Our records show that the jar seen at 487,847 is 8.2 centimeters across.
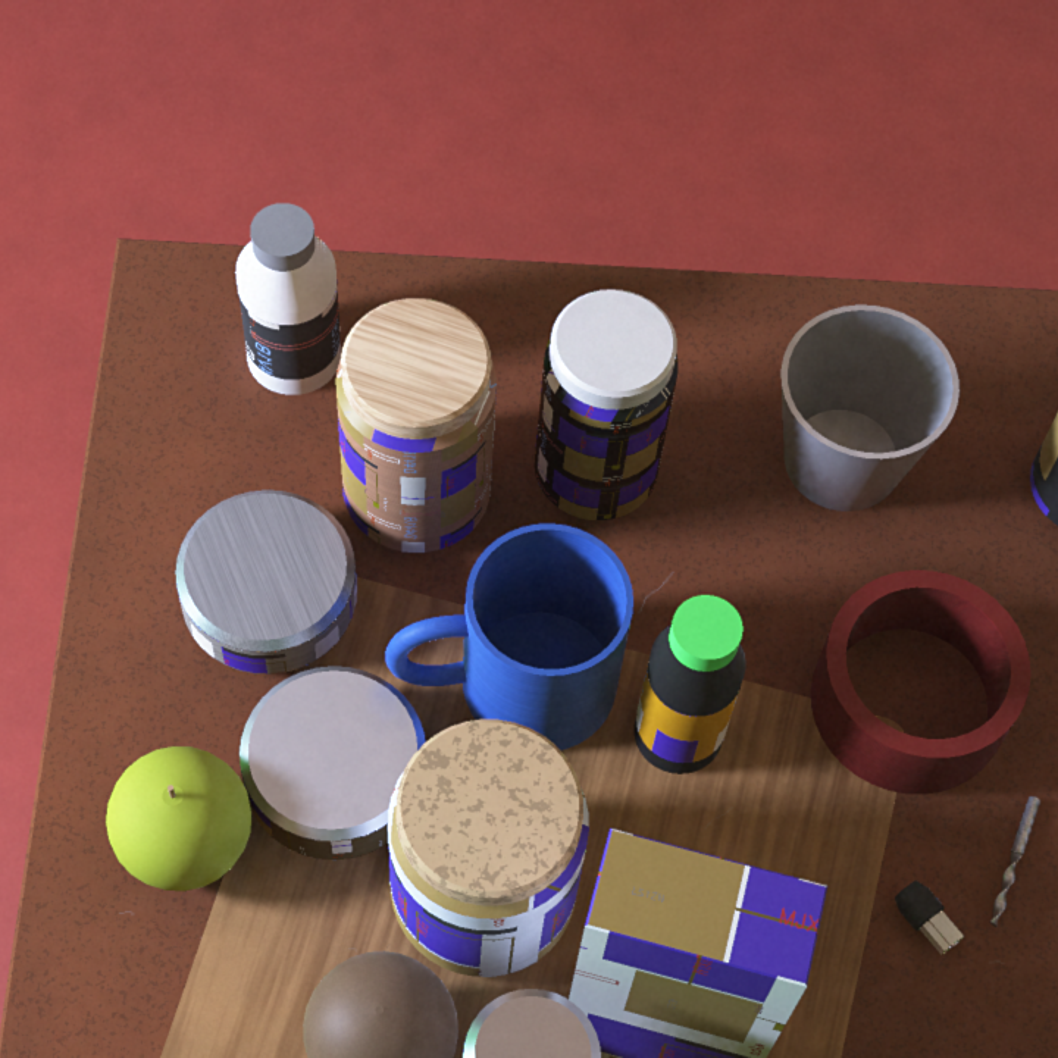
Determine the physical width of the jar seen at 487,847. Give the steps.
Real size ~ 8.2 cm (from the question)
Answer: 8.2 cm
